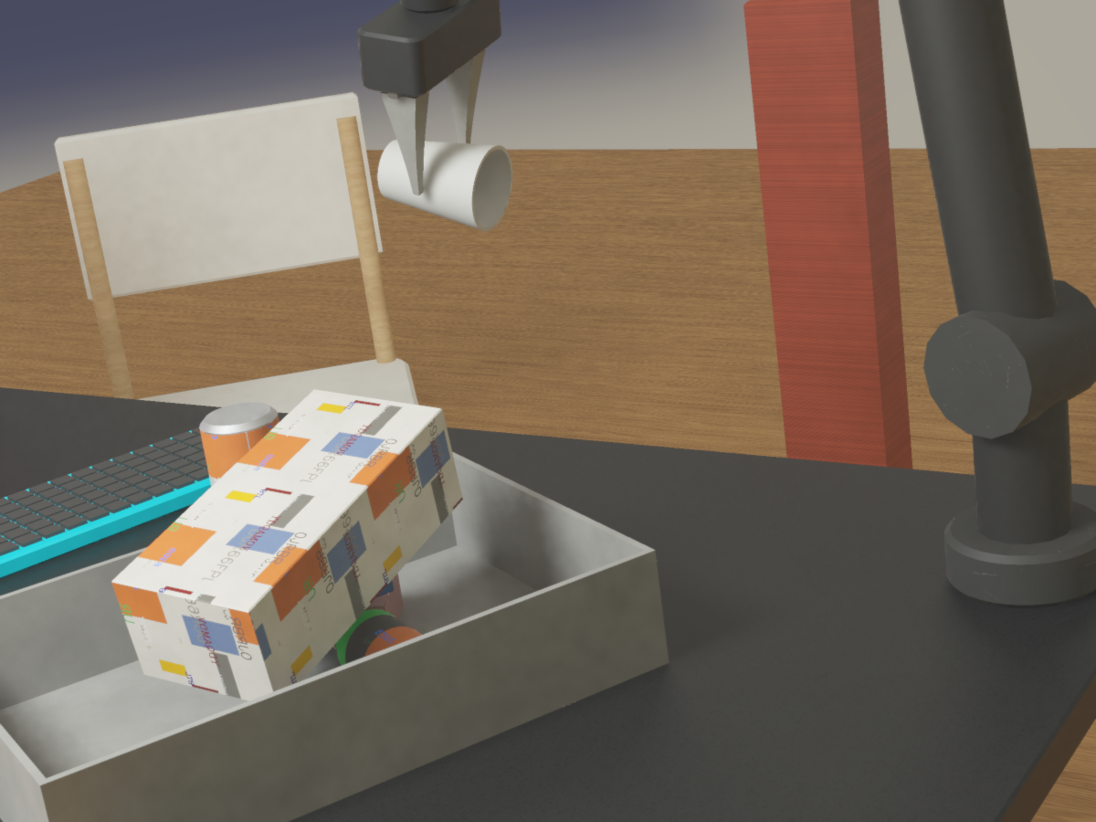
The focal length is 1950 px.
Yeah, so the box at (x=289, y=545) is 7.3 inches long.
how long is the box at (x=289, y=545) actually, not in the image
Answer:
7.3 inches.
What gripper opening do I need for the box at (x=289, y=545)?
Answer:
3.7 inches.
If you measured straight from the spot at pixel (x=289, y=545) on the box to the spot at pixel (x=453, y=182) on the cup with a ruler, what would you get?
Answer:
15.2 inches.
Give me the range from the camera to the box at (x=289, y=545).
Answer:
34.4 inches.
